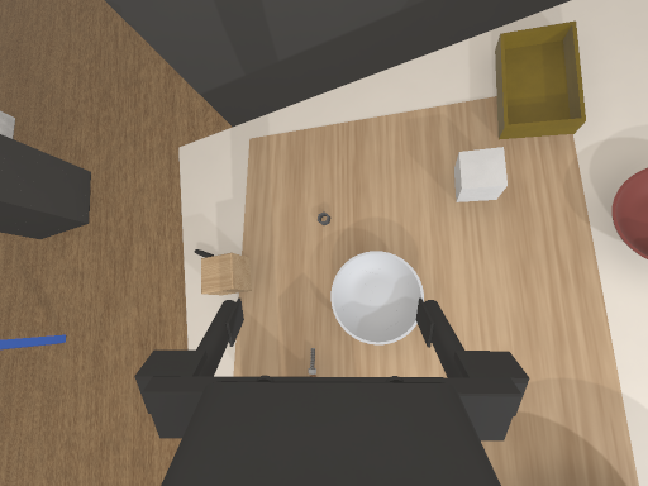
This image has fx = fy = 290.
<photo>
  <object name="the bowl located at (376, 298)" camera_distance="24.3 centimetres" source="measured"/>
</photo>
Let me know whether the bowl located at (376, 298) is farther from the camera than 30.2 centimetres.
Nope
